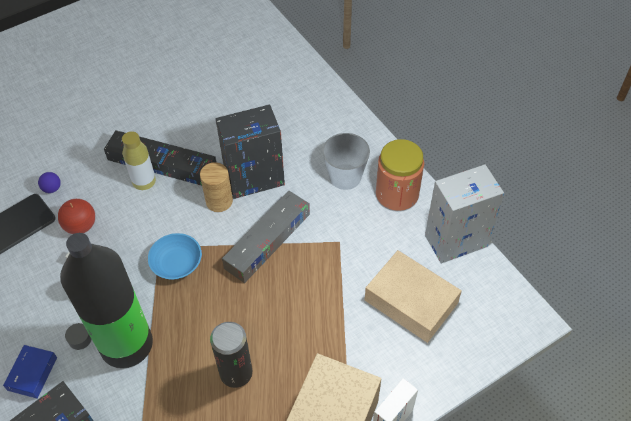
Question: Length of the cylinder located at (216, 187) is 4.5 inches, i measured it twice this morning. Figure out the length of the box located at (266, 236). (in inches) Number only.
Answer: 8.9

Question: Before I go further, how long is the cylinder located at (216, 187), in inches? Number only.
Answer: 4.5

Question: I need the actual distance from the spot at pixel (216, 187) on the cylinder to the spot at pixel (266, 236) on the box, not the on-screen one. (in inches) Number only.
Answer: 6

